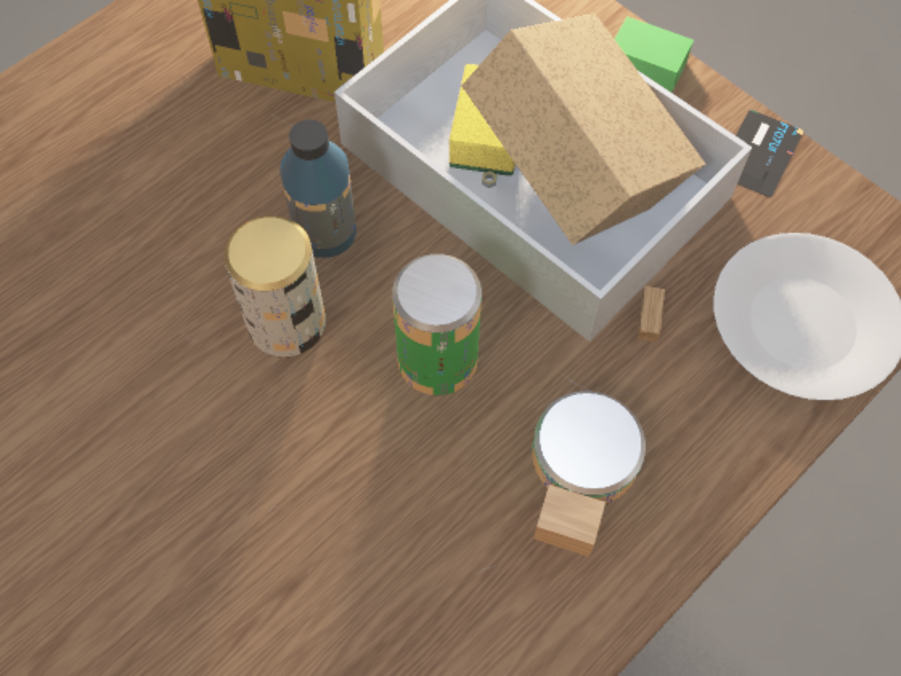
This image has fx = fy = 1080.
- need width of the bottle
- 5.3 centimeters.
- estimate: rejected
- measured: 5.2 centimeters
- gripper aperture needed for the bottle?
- 5.2 centimeters.
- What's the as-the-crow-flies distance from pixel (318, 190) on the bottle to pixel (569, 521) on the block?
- 31.4 centimeters.
